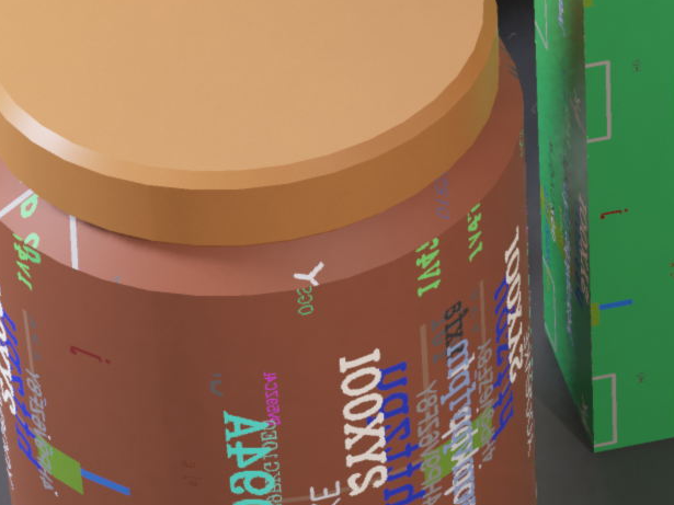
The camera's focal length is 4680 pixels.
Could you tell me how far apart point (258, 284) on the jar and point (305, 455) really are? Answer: A string stretched from point (258, 284) on the jar to point (305, 455) would measure 0.036 m.
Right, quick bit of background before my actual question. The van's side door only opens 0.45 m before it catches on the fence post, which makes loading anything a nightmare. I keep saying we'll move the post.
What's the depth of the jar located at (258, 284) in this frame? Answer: Relative to the camera, the jar located at (258, 284) sits at a depth of 0.711 m.
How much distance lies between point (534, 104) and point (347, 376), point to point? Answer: The 3D distance between point (534, 104) and point (347, 376) comes to 0.201 m.
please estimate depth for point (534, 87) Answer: In camera coordinates, point (534, 87) has a depth of 0.922 m.
